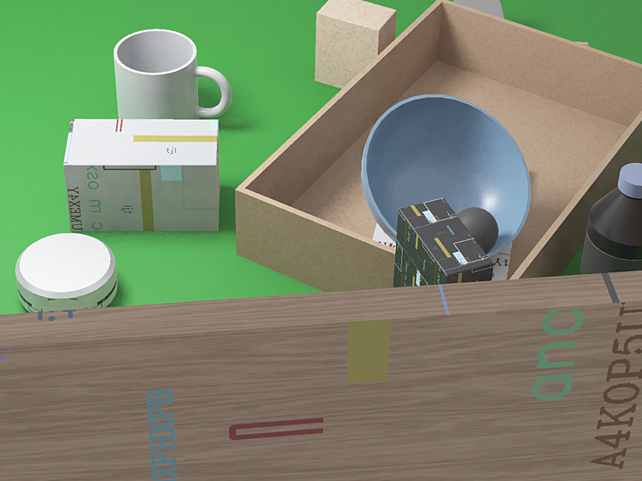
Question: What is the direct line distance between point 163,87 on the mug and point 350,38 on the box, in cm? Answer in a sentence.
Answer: A straight line from point 163,87 on the mug to point 350,38 on the box would be 20.4cm long.

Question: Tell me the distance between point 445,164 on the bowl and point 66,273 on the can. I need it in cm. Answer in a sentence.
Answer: A string stretched from point 445,164 on the bowl to point 66,273 on the can would measure 35.9cm.

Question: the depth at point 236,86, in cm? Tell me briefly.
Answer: Point 236,86 is at a depth of 161.1cm.

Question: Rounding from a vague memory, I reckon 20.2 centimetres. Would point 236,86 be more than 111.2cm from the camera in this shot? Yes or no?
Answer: yes

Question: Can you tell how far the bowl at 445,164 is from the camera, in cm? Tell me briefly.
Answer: The bowl at 445,164 sits 143cm from the camera.

